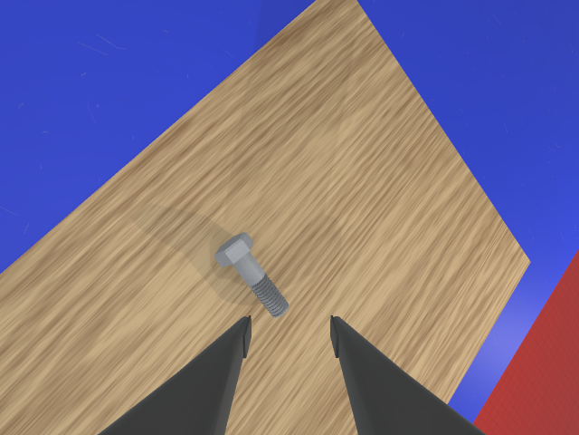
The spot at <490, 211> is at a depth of 327 mm.
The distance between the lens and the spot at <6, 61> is 169 mm.
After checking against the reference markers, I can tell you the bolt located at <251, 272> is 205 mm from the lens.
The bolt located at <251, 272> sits 205 mm from the camera.
